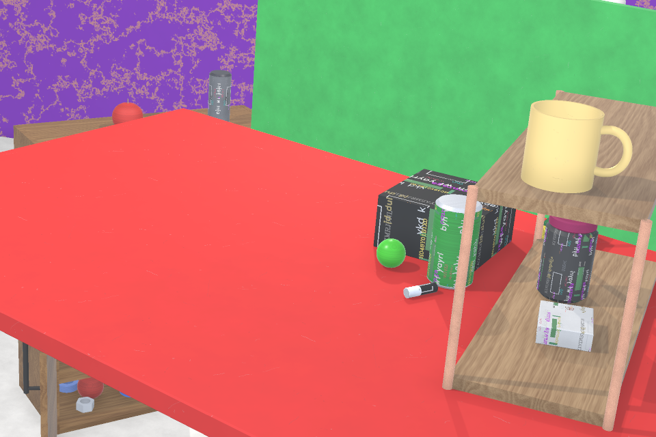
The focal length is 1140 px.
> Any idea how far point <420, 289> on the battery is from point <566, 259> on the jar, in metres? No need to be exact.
0.2
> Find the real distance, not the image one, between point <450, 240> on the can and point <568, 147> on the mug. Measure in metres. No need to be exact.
0.4
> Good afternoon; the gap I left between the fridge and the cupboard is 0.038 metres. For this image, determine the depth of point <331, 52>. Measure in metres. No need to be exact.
2.4
